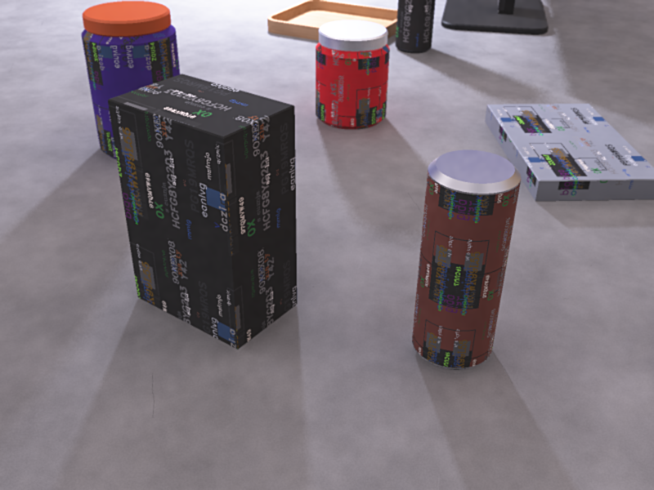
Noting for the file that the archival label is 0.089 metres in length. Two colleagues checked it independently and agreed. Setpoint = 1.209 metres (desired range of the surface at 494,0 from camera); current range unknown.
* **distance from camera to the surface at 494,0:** 1.296 metres
